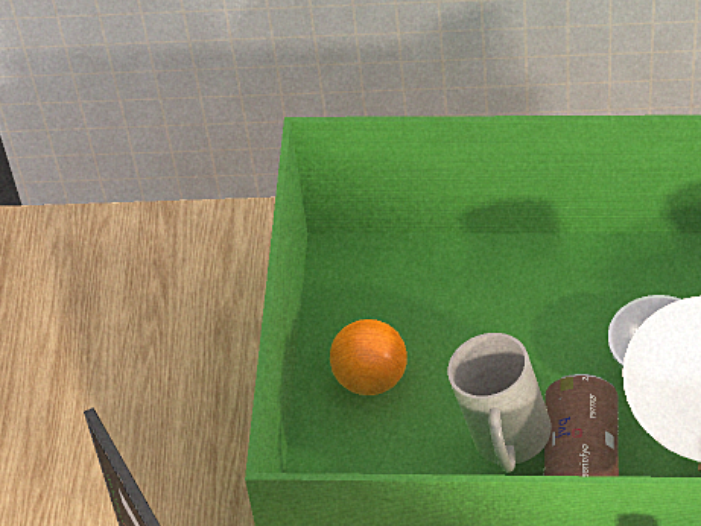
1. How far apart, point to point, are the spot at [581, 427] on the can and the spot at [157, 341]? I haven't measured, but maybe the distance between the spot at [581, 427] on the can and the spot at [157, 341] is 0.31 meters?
0.44 meters.
